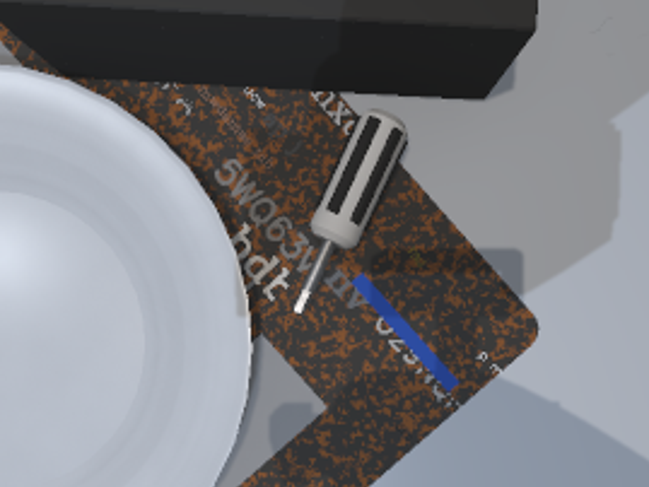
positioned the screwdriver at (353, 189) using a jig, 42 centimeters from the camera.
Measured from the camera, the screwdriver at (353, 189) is 42 centimeters away.
